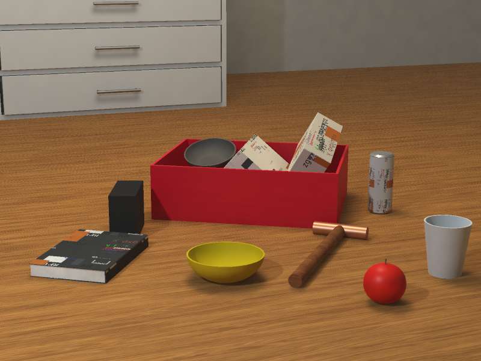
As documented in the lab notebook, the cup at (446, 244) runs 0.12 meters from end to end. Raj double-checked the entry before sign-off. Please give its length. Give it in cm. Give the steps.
Actual size ≈ 12.0 cm (as stated)
Answer: 12.0 cm
